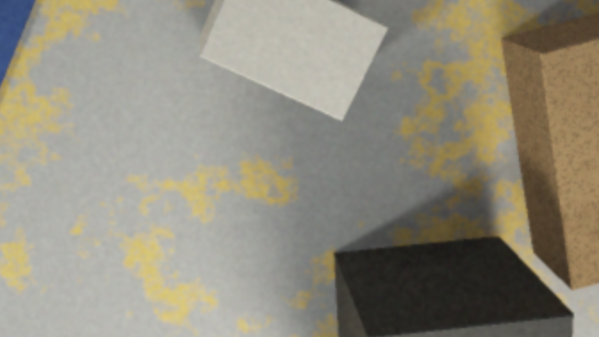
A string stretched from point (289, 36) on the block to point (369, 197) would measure 112 mm.
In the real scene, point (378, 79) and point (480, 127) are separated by 54 mm, point to point.
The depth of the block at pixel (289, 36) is 301 mm.
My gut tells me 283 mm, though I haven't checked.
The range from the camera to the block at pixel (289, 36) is 301 mm.
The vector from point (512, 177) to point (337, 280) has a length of 97 mm.
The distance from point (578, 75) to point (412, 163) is 86 mm.
